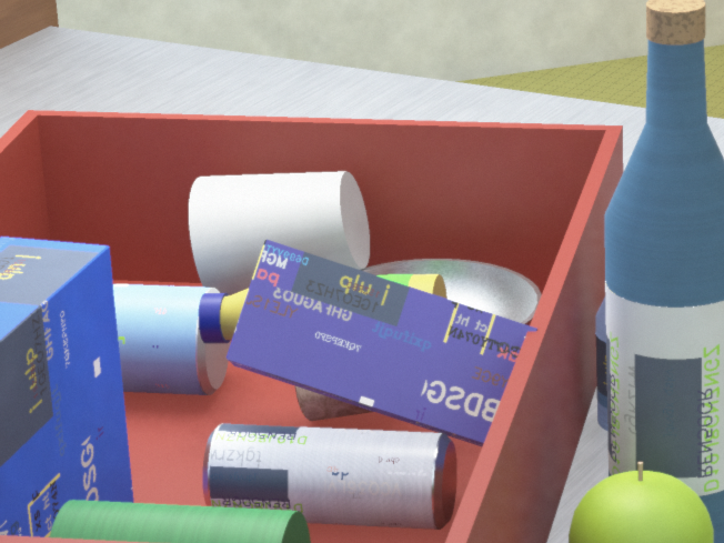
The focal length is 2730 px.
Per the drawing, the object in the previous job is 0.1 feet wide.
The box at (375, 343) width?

0.2 feet

